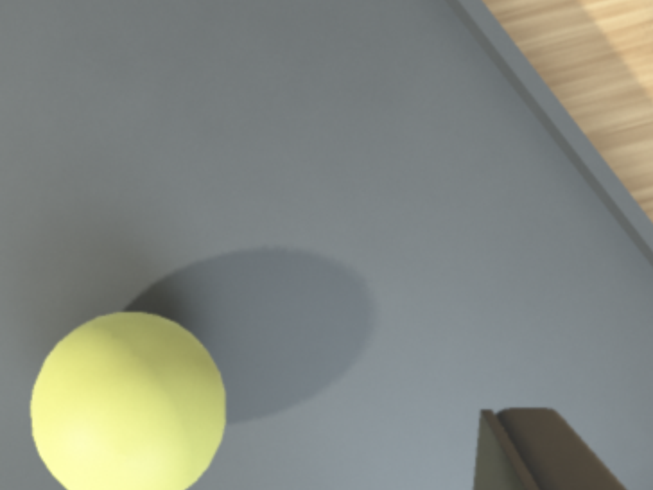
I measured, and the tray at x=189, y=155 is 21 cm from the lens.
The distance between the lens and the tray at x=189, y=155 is 21 cm.
